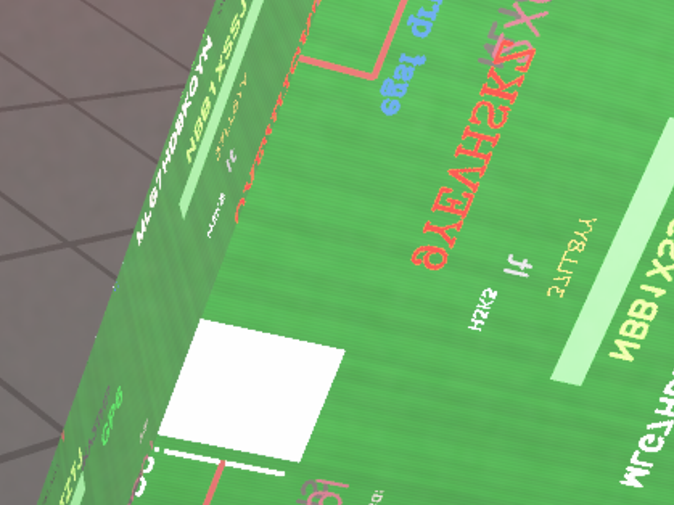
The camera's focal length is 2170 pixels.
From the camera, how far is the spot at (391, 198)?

9.7 in

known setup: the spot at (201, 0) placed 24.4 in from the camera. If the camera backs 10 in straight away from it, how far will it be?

34.4 in

